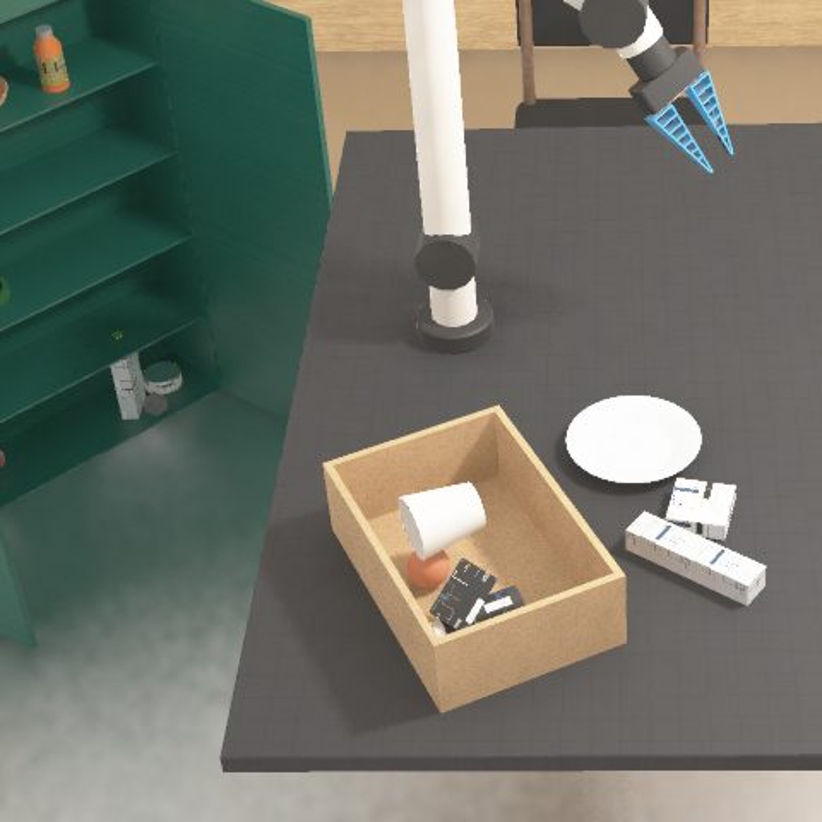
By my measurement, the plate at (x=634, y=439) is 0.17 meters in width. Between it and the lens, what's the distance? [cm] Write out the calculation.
Actual span ≈ 17.0 cm (from the question)
Edges: (567, 439), (699, 439)
Apparent span = 699 − 567 = 132 px
Focal length ≈ 1960 px
Distance from the camera = focal length × actual span / apparent span = 1960 × 17.0 / 132 = 252.4 cm
